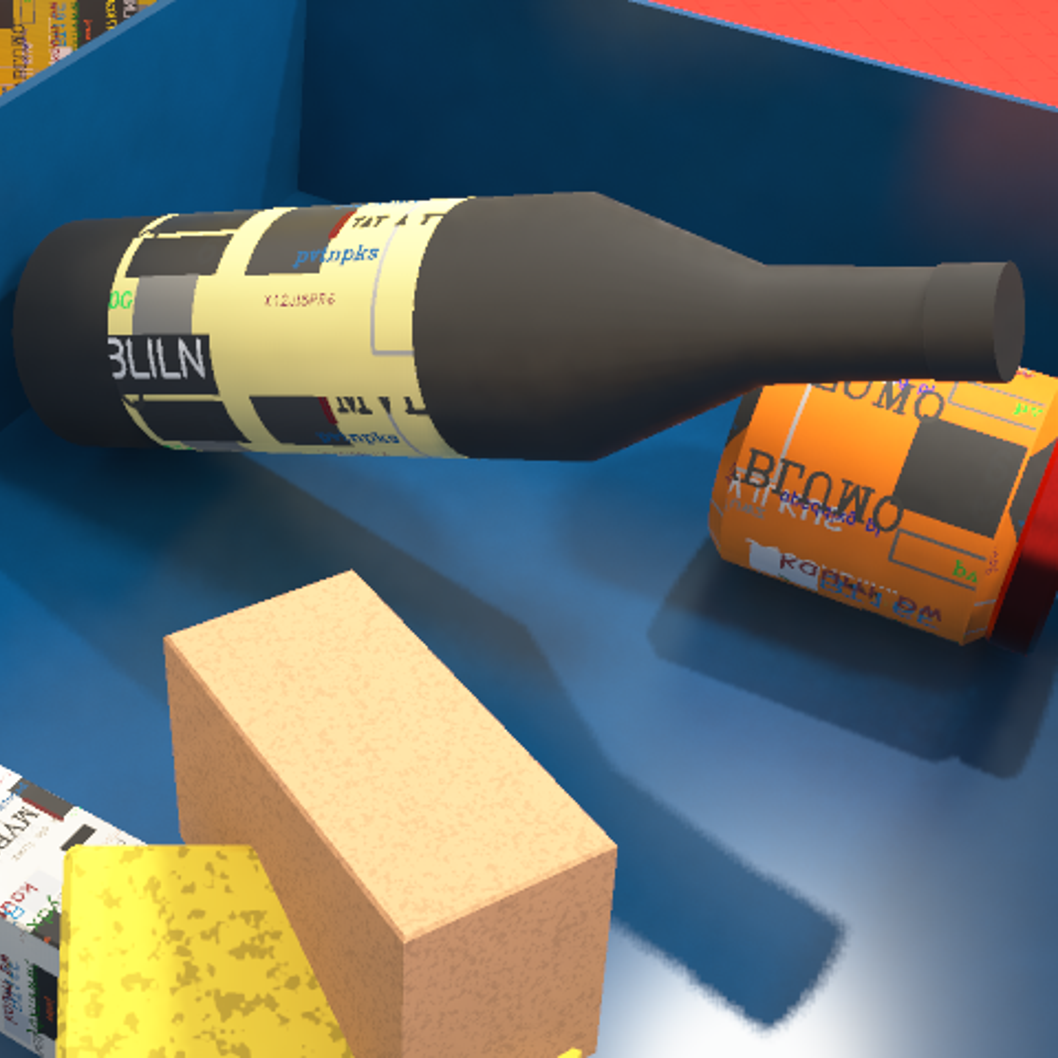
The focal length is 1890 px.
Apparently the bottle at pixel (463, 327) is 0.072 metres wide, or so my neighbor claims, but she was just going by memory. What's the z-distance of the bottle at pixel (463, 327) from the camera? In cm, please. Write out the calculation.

True size ≈ 7.3 cm
Opposite edges: (519, 197), (519, 459)
Apparent size = 459 - 197 = 262 px
Distance = focal length · true size / apparent size = 1890 · 7.3 / 262 = 52.7 cm
